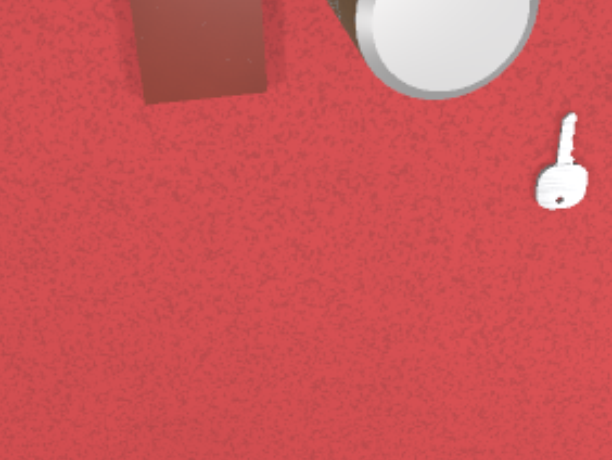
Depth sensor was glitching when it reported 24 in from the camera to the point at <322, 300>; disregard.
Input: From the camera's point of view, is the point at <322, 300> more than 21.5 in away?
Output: no
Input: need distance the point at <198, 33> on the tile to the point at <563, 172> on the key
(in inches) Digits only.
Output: 7.7
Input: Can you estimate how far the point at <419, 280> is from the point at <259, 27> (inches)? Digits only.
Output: 6.6
